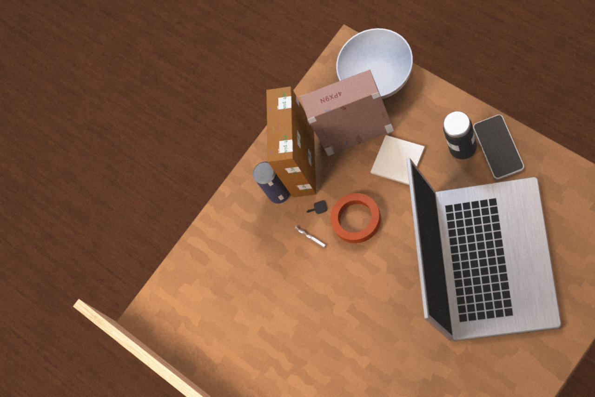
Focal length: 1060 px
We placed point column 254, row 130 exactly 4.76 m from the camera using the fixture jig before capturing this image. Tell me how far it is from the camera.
4.76 m
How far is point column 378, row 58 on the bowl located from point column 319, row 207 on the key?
about 0.54 m
